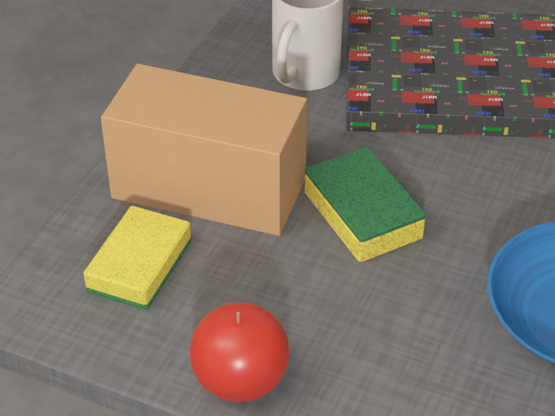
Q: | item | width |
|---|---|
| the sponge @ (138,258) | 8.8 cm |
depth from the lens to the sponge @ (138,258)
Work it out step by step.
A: True size ≈ 8.8 cm (from the question)
Edges: (107, 238), (168, 277)
Size in the image = √((168 − 107)² + (277 − 238)²) = 72 px
Focal length ≈ 1250 px
Depth = focal length × true size / size in the image = 1250 × 8.8 / 72 = 152.8 cm
